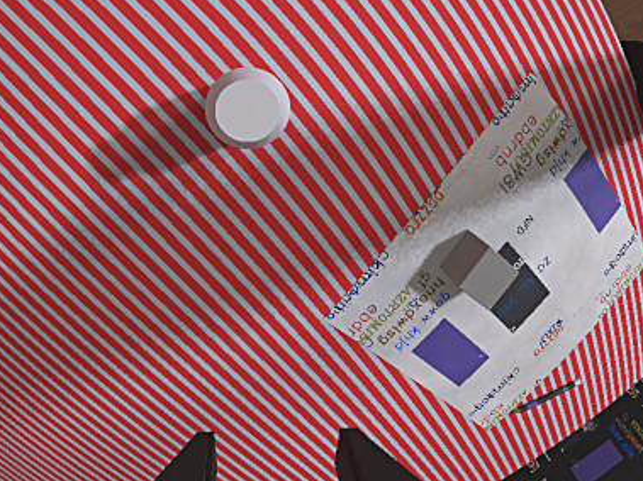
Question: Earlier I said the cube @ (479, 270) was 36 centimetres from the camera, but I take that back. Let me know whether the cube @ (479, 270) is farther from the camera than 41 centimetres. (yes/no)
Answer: No.

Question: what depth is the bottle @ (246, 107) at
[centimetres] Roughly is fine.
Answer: Roughly 19 centimetres.

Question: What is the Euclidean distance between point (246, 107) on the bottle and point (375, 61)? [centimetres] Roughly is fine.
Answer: Roughly 15 centimetres.

